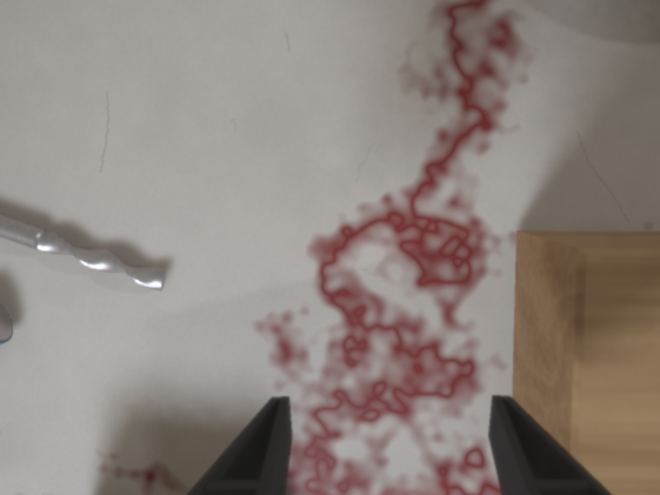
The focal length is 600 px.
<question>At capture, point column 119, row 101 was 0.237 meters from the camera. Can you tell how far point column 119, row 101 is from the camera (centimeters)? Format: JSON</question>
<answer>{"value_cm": 23.7}</answer>
